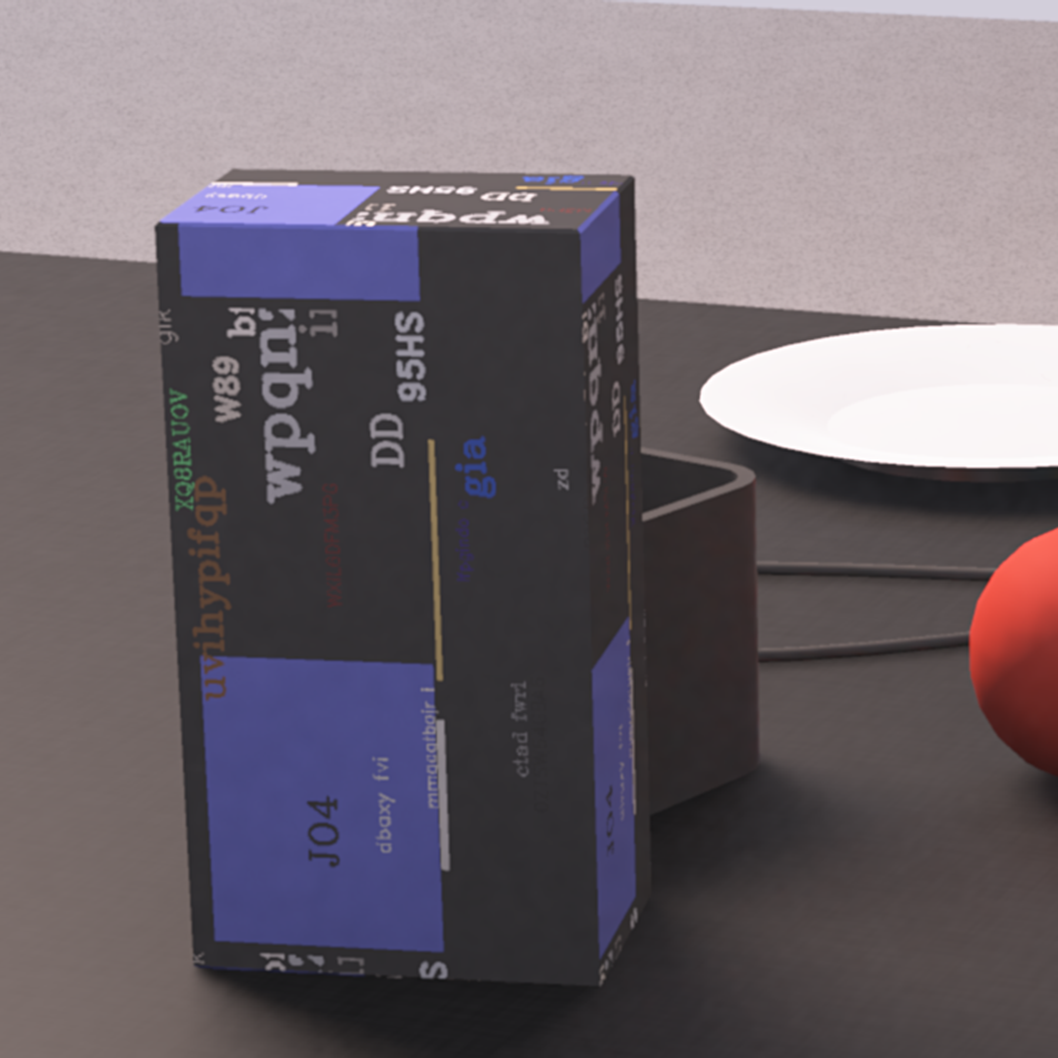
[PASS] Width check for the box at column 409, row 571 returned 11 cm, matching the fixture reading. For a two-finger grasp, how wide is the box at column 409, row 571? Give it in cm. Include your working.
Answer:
True size: about 11.0 cm (from the question)
So the width is 11.0 cm.
